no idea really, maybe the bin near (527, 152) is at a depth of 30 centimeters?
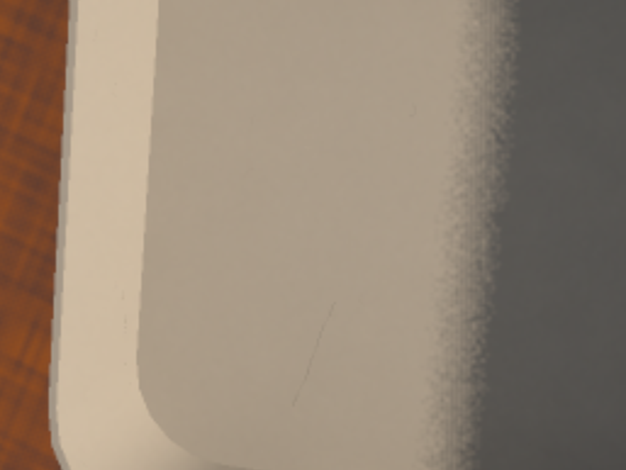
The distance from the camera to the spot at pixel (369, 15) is 34.4 centimeters.
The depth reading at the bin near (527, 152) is 34 centimeters.
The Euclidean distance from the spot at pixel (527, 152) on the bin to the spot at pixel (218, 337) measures 9.8 centimeters.
